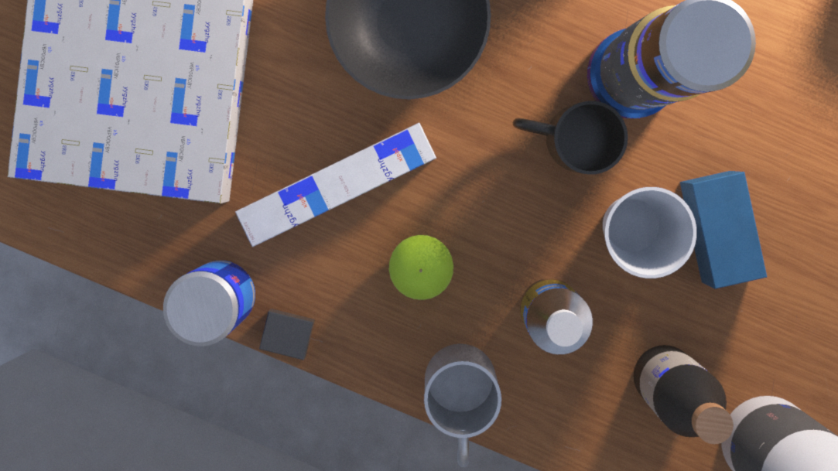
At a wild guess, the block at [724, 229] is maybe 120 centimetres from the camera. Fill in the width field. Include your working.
Distance from the camera ≈ 122.8 cm
Edges: (696, 235), (755, 222)
Apparent size = √((755 - 696)² + (235 - 222)²) = 60 px
Focal length ≈ 1340 px
True size = distance from the camera · apparent size / focal length = 122.8 · 60 / 1340 = 5.5 cm
